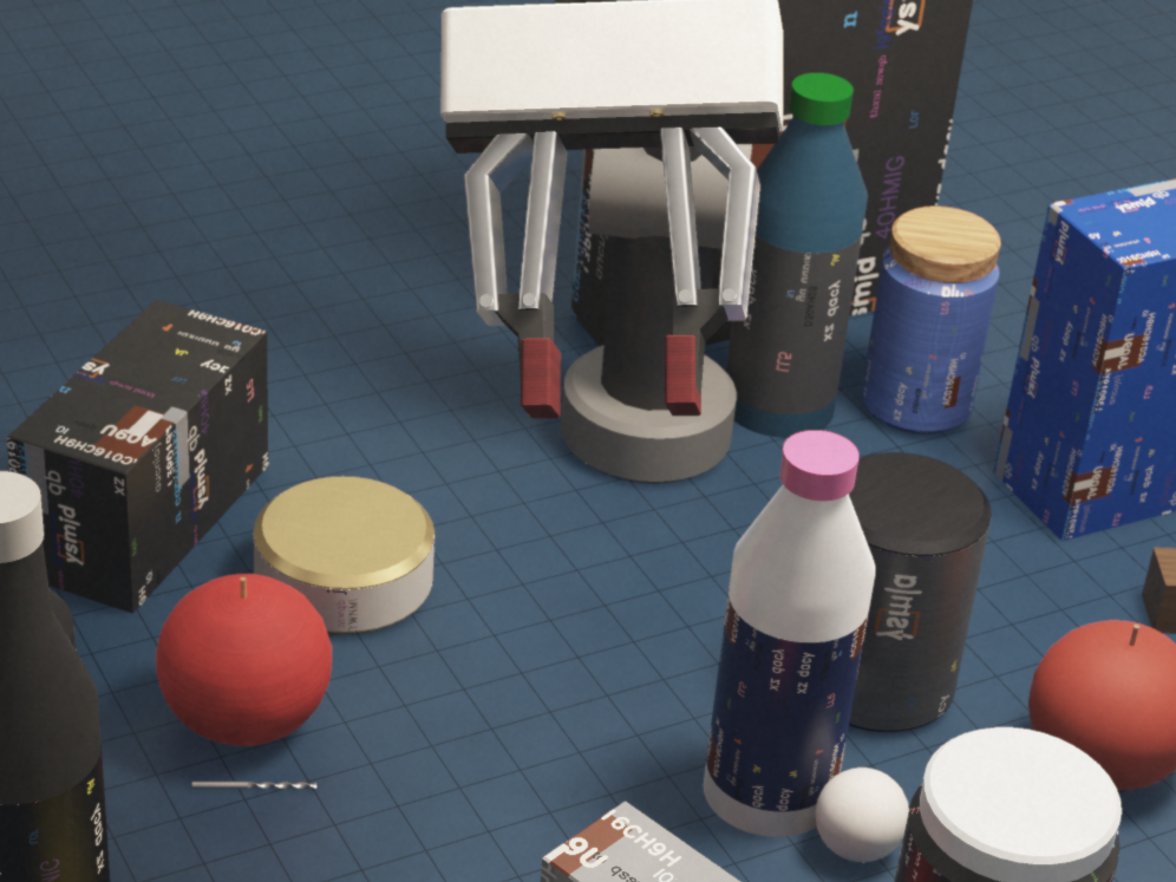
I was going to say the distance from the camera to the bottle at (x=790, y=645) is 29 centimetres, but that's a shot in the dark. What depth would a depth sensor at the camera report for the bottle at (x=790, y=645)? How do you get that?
Actual size: about 5.7 cm
Edges: (724, 623), (862, 643)
Size in pixels = sqrt((862 - 724)^2 + (643 - 623)^2) = 139 px
Focal length: about 2510 px
Distance from the camera = focal length * actual size / size in pixels = 2510 * 5.7 / 139 = 102.9 cm
